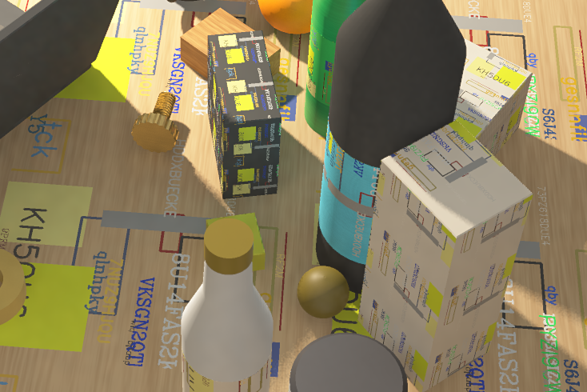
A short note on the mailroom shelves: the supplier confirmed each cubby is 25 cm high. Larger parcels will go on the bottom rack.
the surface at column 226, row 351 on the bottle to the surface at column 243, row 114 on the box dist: 25 cm
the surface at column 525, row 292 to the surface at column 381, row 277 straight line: 15 cm
